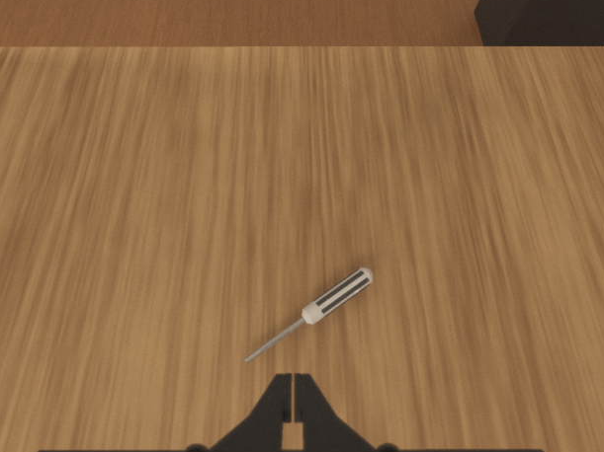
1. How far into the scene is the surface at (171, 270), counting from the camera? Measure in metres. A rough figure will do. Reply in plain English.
Around 0.24 m.
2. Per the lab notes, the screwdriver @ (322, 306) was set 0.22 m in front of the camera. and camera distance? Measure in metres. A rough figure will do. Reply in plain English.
0.22 m.
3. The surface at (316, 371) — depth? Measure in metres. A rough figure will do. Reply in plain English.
The depth is 0.22 m.
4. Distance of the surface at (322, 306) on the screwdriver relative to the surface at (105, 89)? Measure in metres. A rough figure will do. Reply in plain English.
I get 0.24 m.
